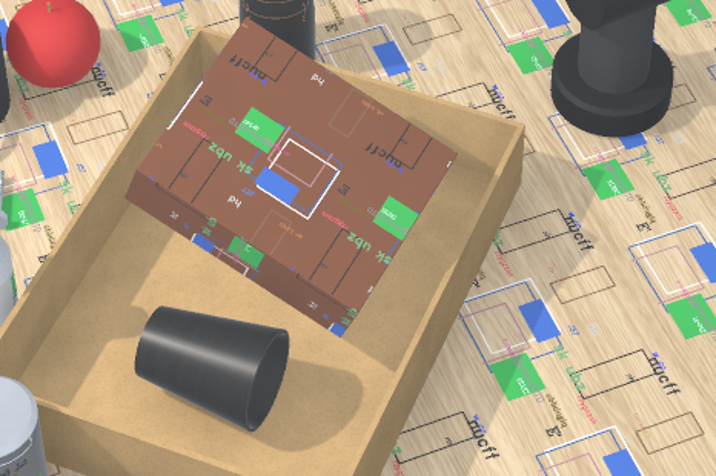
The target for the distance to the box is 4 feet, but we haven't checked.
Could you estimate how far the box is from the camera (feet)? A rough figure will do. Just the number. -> 6
